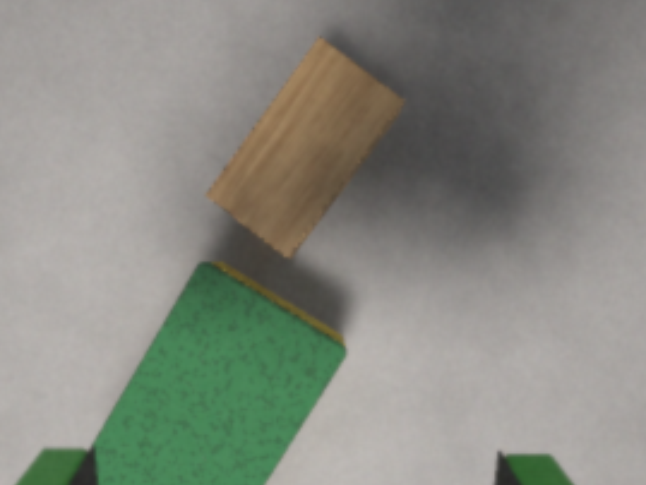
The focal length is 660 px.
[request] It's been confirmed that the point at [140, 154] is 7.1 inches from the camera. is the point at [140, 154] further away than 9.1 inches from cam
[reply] no
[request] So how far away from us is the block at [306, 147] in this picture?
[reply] ~6.4 inches
